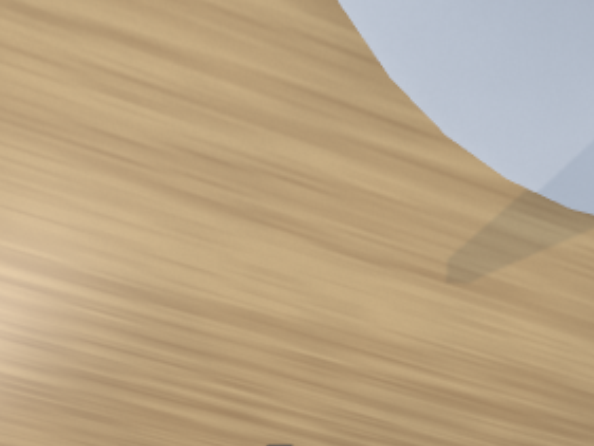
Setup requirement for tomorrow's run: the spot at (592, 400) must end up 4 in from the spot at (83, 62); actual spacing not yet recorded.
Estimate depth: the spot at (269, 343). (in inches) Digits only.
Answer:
6
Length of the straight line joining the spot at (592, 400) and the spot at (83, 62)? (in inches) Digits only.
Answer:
6
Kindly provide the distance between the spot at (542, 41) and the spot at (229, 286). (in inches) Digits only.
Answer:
4
